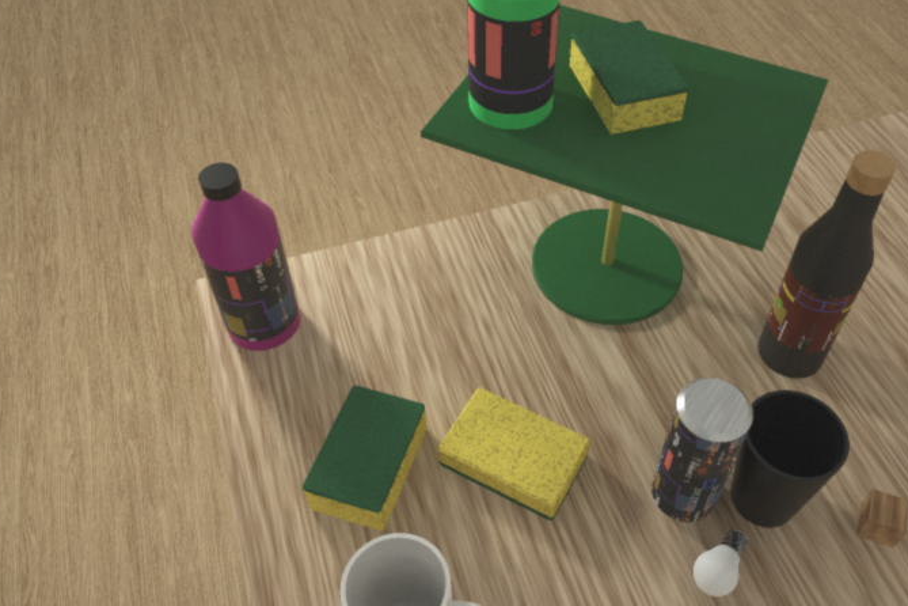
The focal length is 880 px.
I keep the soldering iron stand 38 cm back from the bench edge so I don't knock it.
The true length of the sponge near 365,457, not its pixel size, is 10 cm.
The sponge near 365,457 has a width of 7 cm.
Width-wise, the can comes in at 5 cm.
